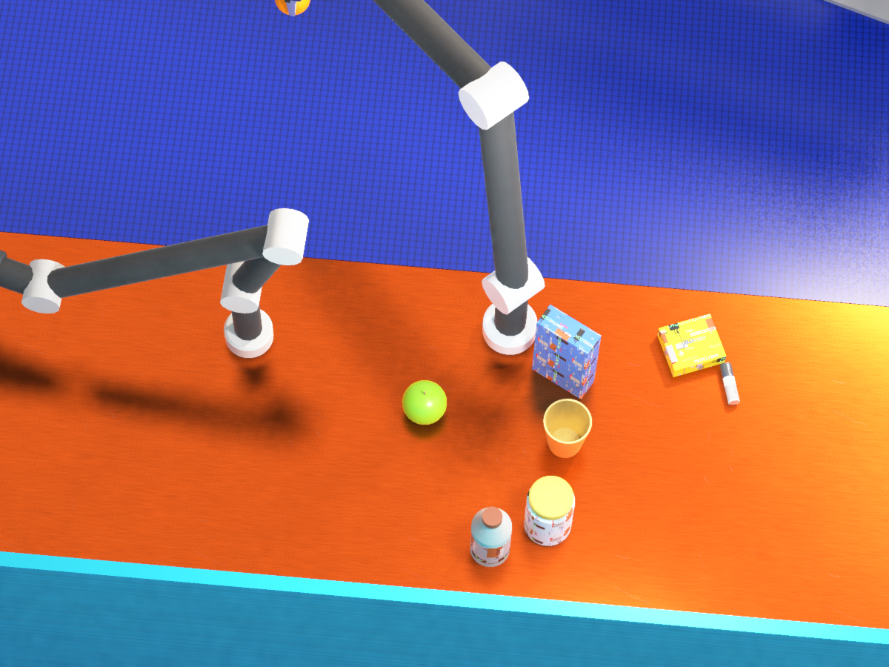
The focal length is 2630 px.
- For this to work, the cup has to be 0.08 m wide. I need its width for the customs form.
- 0.07 m
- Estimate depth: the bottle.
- 3.89 m
